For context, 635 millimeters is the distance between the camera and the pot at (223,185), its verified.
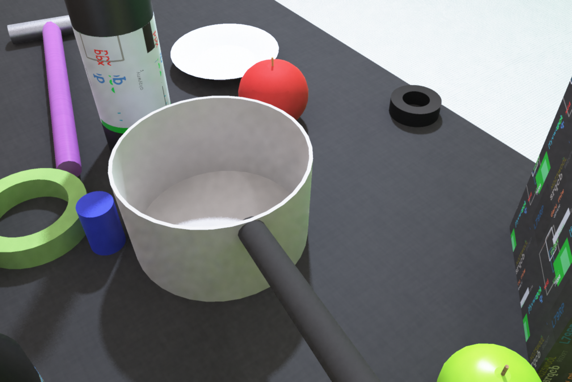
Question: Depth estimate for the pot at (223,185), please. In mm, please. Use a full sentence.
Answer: The range from the camera to the pot at (223,185) is 635 millimeters.

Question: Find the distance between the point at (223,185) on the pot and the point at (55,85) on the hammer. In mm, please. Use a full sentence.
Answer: Between the point at (223,185) on the pot and the point at (55,85) on the hammer, the distance is 297 millimeters.

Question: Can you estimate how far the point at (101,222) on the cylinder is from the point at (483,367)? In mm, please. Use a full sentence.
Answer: The vector from the point at (101,222) on the cylinder to the point at (483,367) has a length of 366 millimeters.

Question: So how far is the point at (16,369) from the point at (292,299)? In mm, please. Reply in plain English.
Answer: Straight-line distance, the point at (16,369) to the point at (292,299): 174 millimeters.

